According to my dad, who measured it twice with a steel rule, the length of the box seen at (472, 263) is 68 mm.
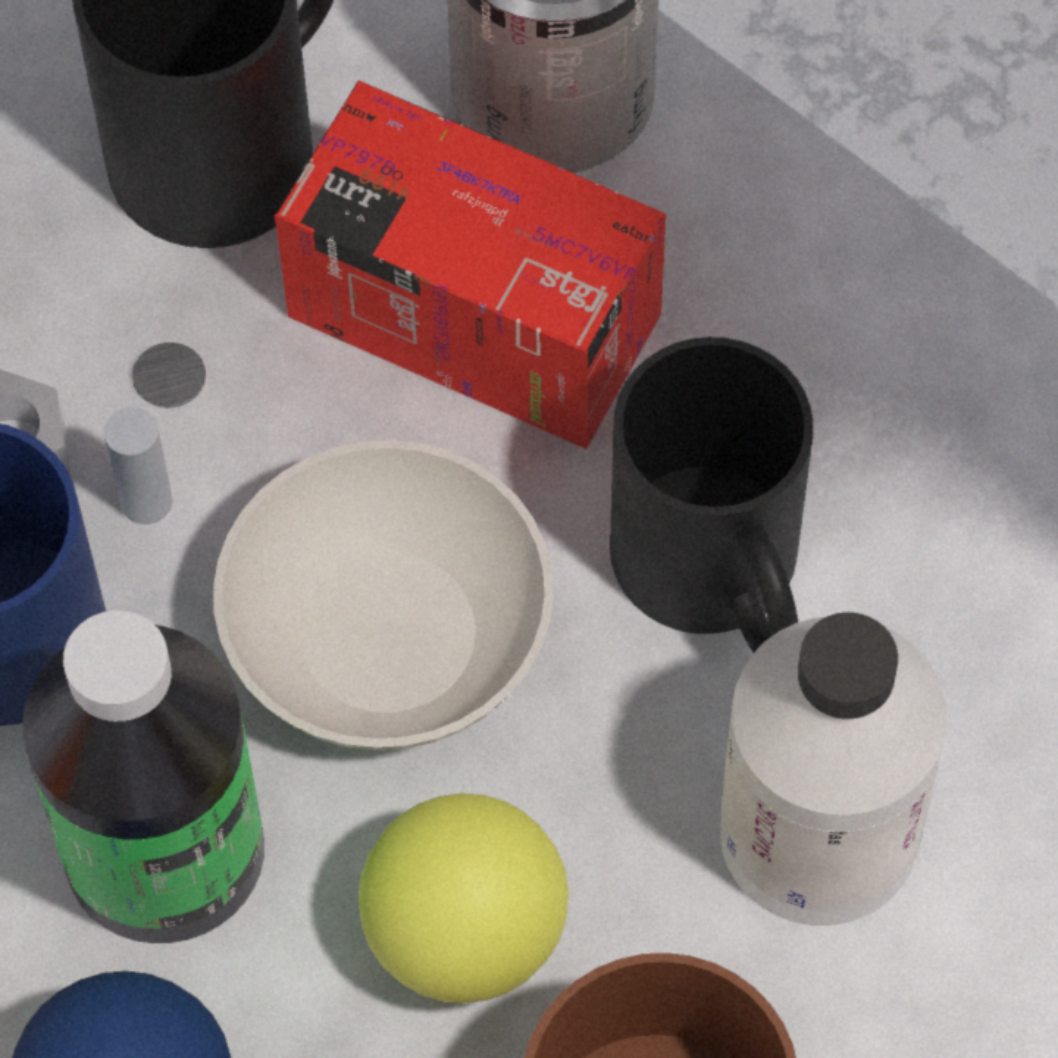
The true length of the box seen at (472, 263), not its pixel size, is 68 mm.
